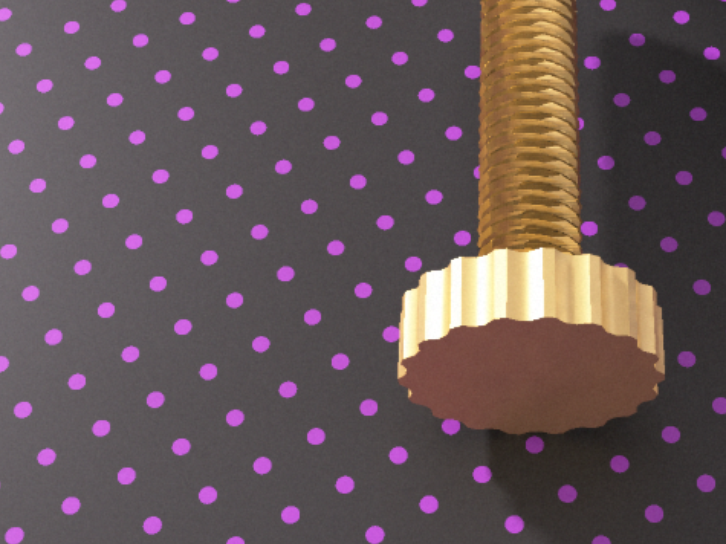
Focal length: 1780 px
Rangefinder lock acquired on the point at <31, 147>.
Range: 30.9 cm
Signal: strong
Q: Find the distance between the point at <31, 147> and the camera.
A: 30.9 cm
